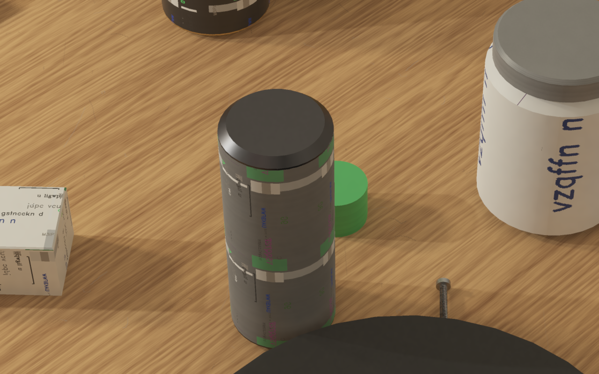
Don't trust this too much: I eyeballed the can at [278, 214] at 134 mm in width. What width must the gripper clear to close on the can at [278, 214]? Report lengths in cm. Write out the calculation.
Distance from the camera ≈ 80.4 cm
Edge pixels: (224, 222), (334, 214)
Size in the image = √((334 - 224)² + (222 - 214)²) = 110 px
Focal length ≈ 1710 px
Physical size = distance from the camera · size in the image / focal length = 80.4 · 110 / 1710 = 5.2 cm
